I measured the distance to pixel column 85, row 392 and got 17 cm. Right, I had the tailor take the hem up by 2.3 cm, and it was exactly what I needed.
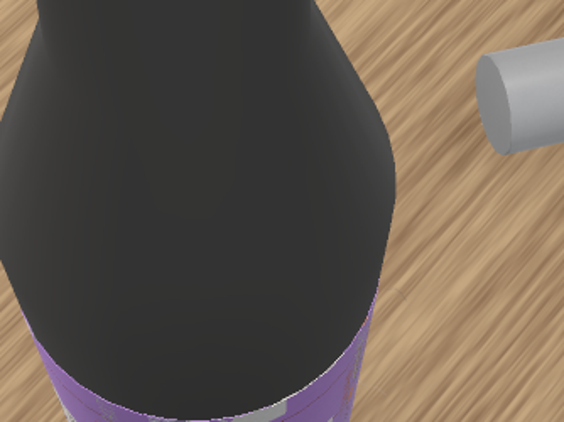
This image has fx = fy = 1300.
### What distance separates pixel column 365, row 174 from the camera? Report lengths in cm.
14.9 cm

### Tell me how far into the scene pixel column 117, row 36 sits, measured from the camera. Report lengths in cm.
11.3 cm

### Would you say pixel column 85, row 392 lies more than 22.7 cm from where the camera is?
no

